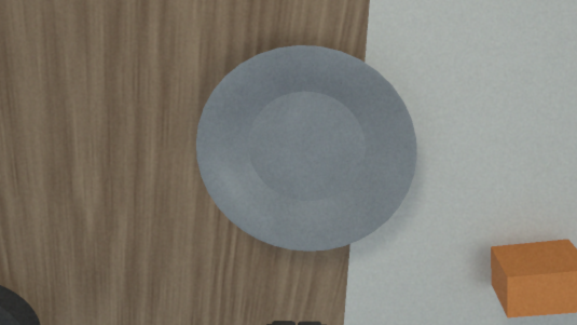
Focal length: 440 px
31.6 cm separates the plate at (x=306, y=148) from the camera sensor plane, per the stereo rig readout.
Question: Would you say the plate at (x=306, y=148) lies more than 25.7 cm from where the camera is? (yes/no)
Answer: yes

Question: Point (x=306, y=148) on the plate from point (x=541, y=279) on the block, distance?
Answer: 18.5 cm

